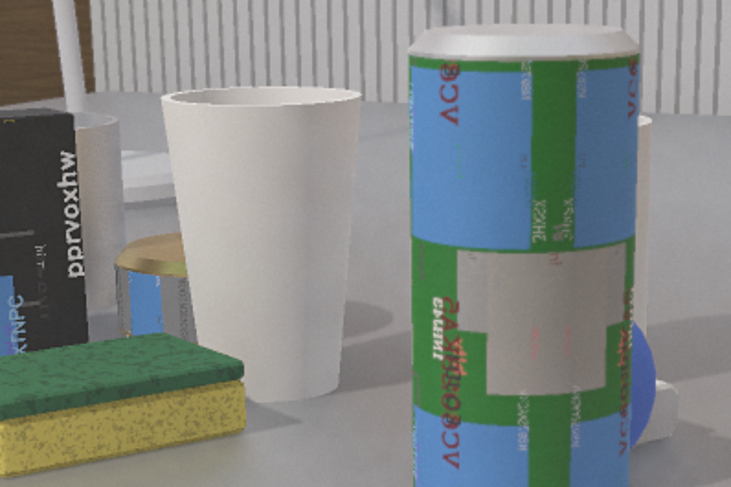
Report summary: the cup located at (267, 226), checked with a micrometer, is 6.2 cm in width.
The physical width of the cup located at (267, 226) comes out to 6.2 cm.
